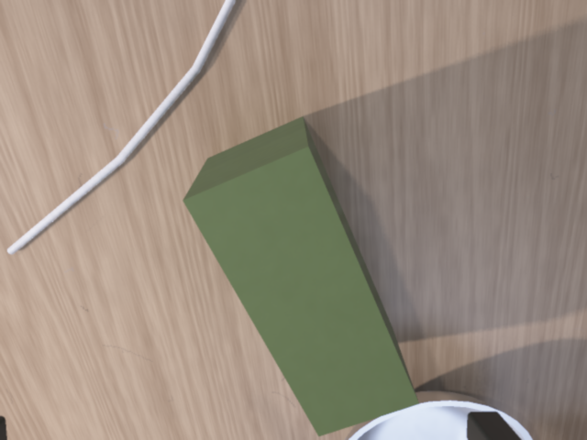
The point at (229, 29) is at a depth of 6 inches.
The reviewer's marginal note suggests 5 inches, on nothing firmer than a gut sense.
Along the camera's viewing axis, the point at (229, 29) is 6 inches out.
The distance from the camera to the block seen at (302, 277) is 6 inches.
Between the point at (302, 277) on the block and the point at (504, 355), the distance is 5 inches.
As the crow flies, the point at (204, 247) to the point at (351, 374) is 3 inches.
